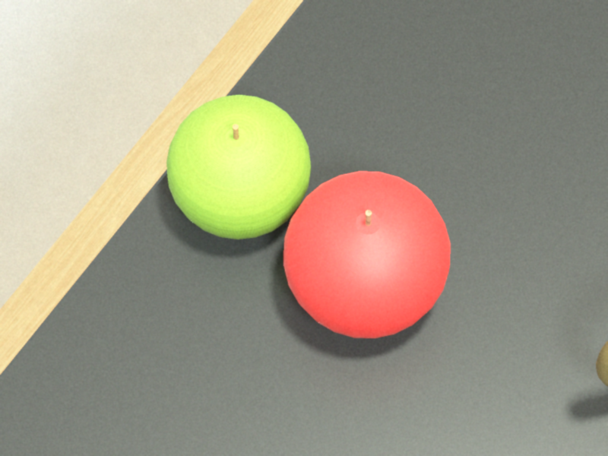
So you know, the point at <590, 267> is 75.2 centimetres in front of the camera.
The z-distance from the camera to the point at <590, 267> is 75.2 centimetres.
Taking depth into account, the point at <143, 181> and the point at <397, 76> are 75 centimetres apart.
